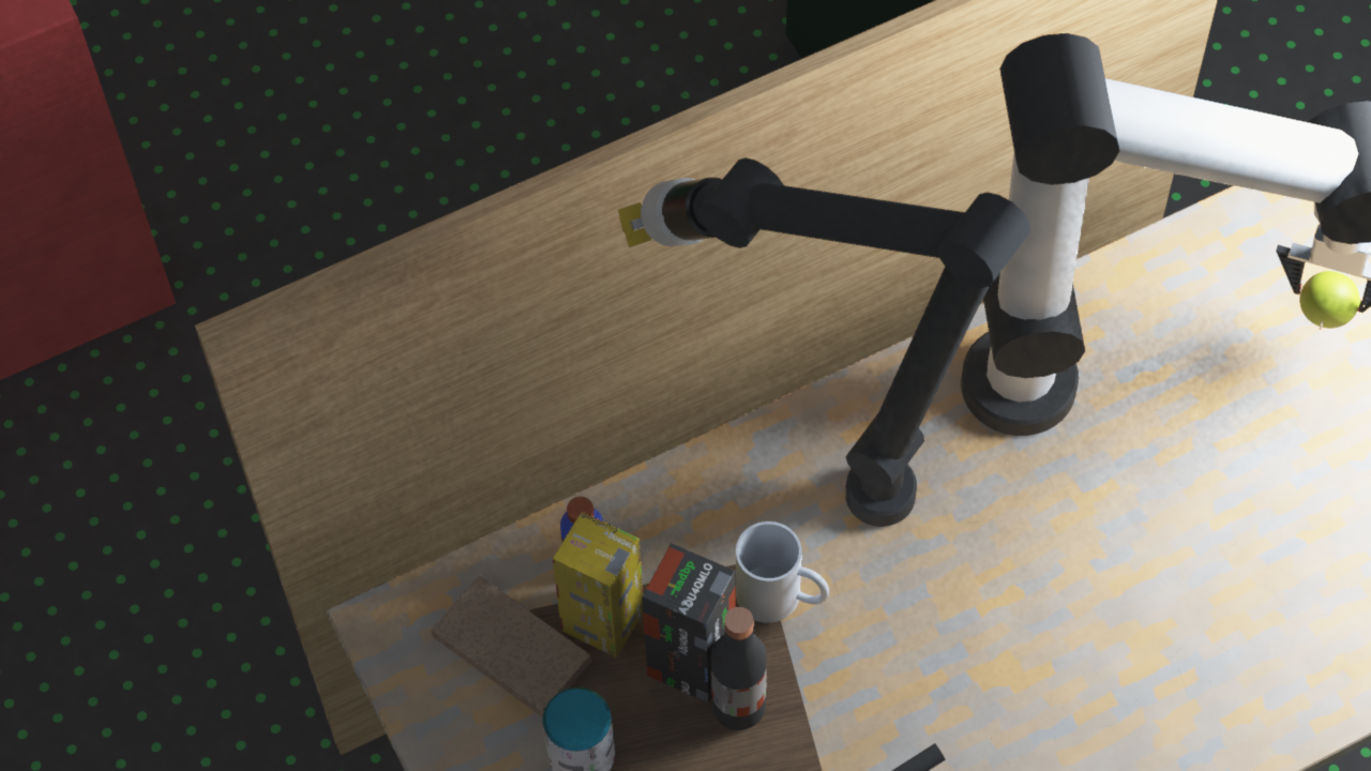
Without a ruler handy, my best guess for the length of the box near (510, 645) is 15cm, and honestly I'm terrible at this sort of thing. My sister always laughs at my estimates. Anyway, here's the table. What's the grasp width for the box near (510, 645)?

~9cm

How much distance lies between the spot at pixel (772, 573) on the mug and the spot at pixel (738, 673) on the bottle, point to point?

~24cm

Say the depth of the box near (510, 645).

~310cm

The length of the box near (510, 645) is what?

~17cm

